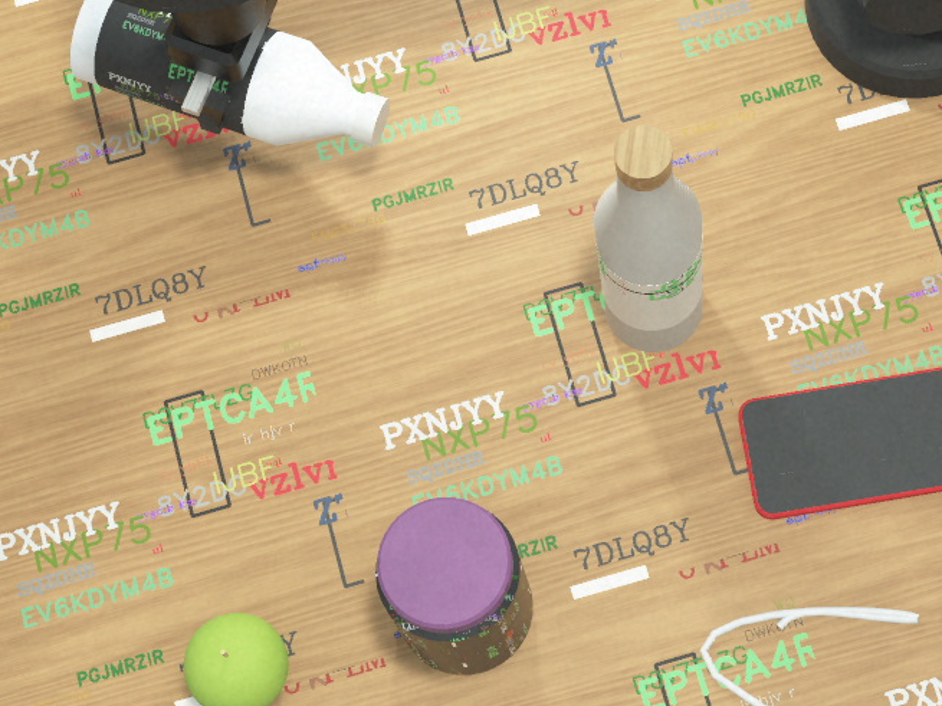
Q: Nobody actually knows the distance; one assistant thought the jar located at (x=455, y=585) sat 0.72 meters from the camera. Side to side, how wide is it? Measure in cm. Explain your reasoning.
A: Depth ≈ 123.2 cm
Edges: (385, 609), (520, 564)
Size in pixels = √((520 - 385)² + (609 - 564)²) = 142 px
Focal length ≈ 2290 px
Physical size = depth · size in pixels / focal length = 123.2 · 142 / 2290 = 7.6 cm
